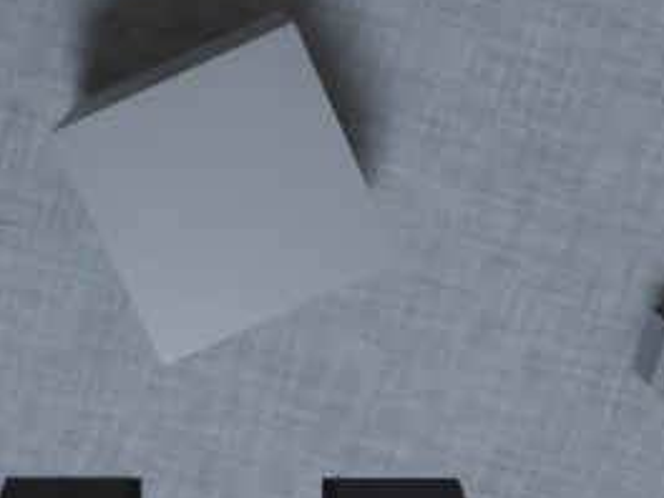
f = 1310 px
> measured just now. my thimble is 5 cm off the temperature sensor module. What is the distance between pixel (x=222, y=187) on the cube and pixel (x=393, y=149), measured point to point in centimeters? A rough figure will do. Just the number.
6
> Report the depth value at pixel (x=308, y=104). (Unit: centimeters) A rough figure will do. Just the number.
24
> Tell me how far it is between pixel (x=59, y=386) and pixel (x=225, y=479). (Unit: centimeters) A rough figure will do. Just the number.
4
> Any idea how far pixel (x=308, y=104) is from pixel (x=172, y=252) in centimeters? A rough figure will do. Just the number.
4
